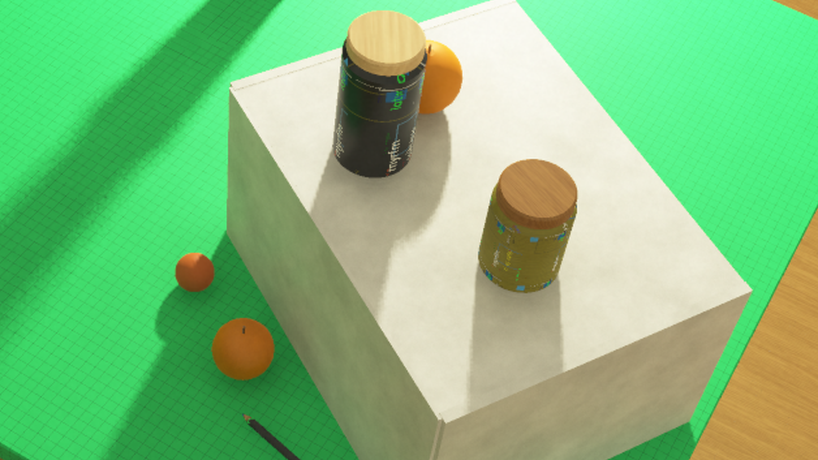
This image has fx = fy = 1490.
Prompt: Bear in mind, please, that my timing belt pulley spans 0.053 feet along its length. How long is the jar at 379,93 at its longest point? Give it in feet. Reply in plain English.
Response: Looks like 0.5 feet.

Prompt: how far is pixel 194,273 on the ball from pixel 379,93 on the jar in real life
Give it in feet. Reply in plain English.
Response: About 1.1 feet apart.

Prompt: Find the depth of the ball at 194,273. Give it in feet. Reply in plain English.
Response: Approximately 4.9 feet.

